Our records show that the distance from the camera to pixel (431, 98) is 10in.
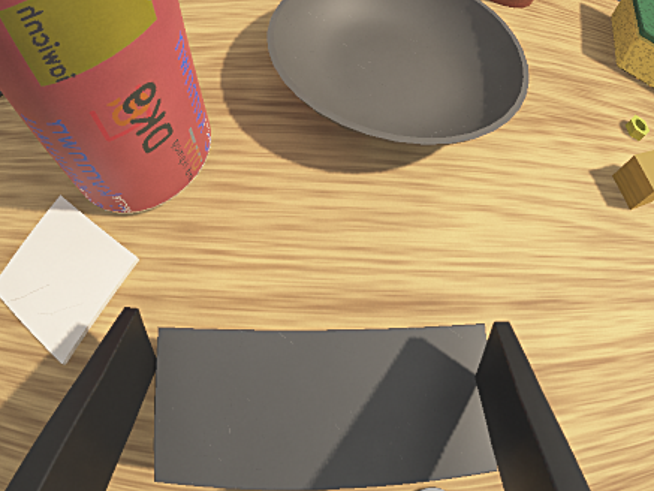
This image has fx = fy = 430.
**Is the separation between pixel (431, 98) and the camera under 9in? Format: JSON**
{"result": false}

